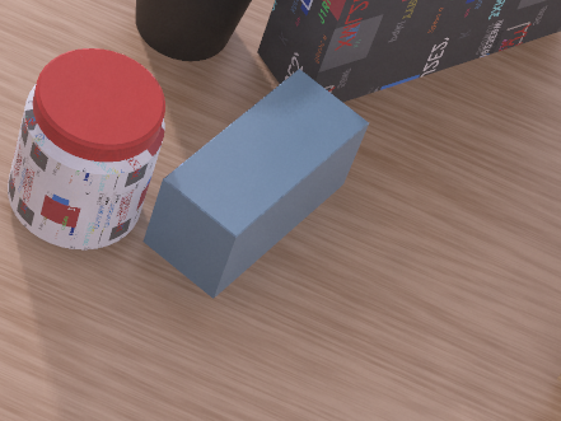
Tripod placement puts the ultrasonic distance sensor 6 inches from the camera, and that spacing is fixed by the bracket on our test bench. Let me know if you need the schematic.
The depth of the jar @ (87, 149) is 46.7 inches.
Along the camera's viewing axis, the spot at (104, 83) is 47.7 inches out.
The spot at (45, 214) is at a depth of 48.5 inches.
